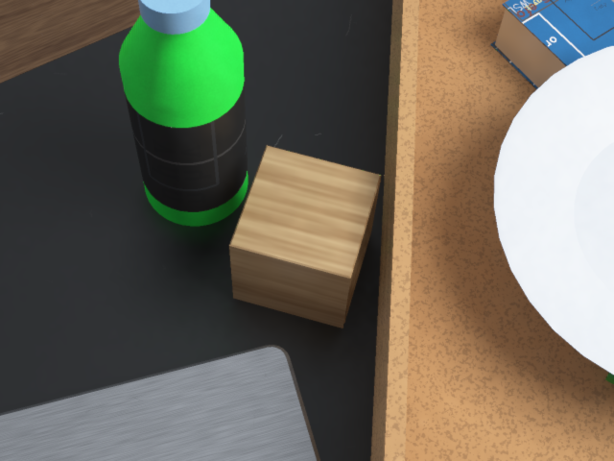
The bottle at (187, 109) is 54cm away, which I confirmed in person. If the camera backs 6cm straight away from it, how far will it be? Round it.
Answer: 60cm
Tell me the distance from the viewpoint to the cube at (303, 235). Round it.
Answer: Around 57cm
